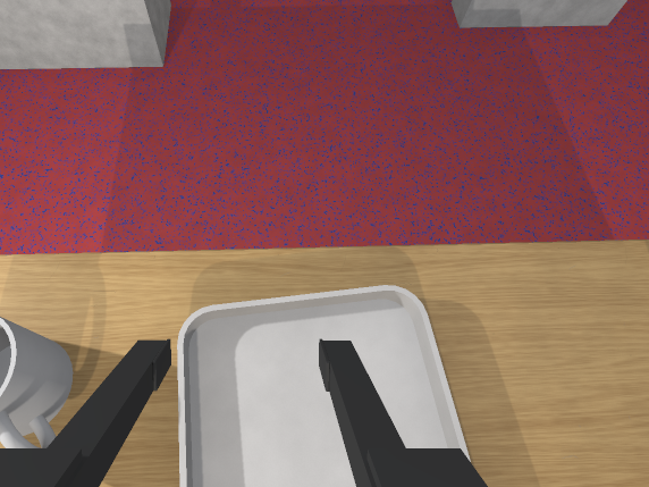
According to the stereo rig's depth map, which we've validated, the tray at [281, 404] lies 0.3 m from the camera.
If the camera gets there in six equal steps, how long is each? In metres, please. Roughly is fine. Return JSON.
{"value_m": 0.05}
